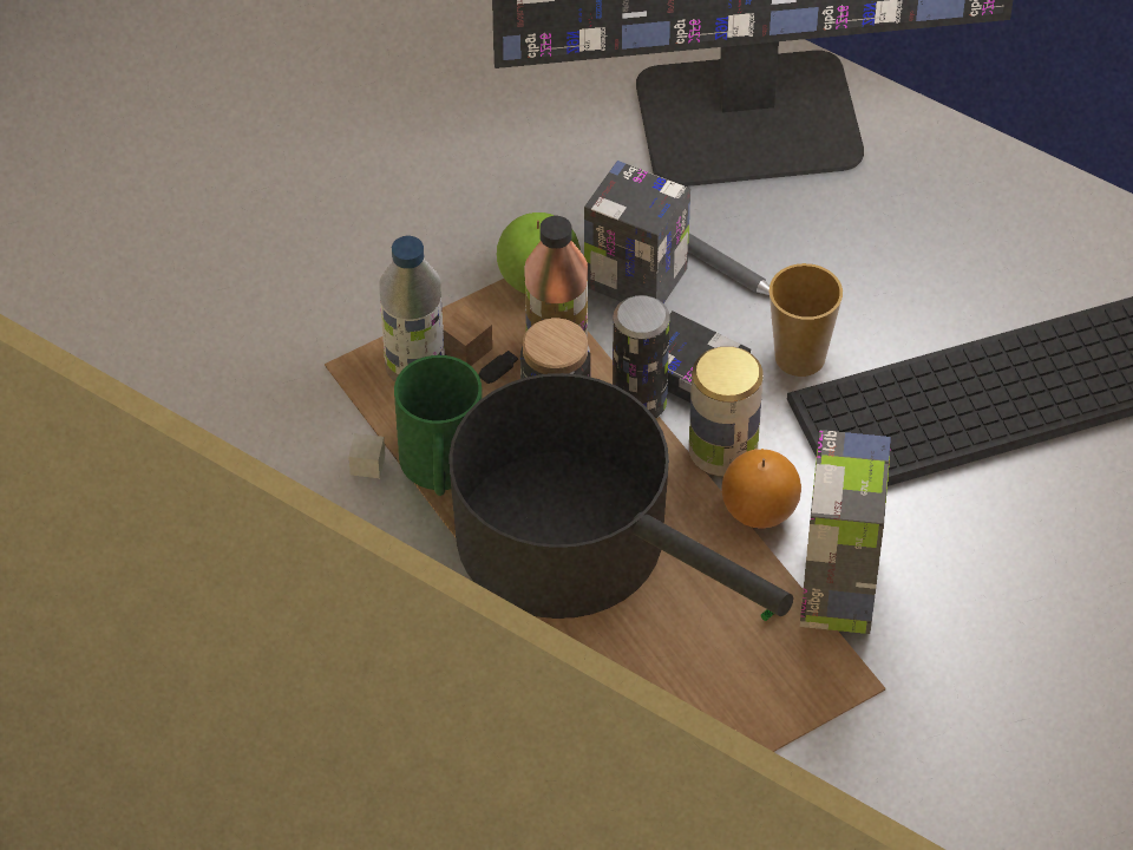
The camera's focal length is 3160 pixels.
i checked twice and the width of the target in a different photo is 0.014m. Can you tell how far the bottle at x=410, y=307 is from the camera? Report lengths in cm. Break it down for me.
True size ≈ 5.6 cm
Edges: (382, 309), (440, 305)
Size in the image = sqrt((440 - 382)^2 + (309 - 305)^2) = 58 px
Distance = focal length * true size / size in the image = 3160 * 5.6 / 58 = 305.1 cm
